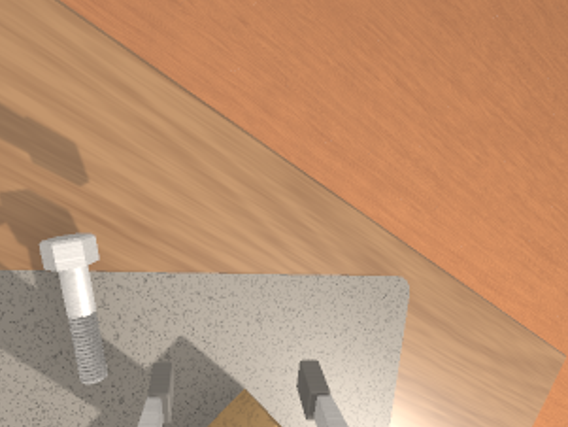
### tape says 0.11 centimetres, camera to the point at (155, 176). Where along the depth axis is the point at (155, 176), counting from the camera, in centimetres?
It looks closer to 16.3 centimetres, so I'd double-check that 0.11 centimetres.

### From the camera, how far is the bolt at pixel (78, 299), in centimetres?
13.4 centimetres

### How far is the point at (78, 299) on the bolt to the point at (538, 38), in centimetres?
165.1 centimetres

